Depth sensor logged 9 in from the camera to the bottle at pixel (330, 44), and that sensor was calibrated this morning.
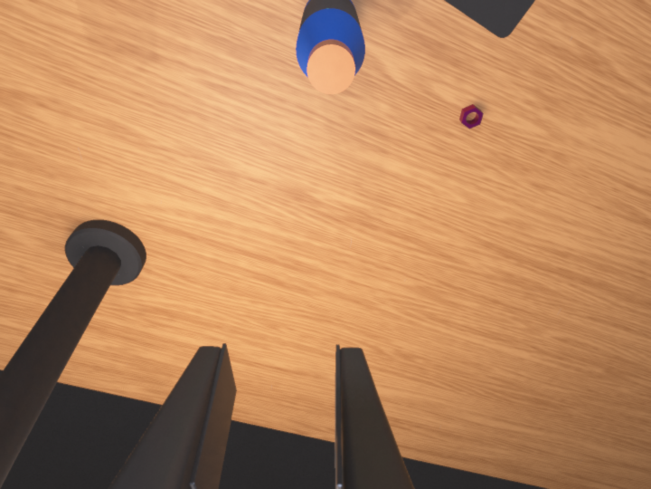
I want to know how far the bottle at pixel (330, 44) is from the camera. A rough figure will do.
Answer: 9 in
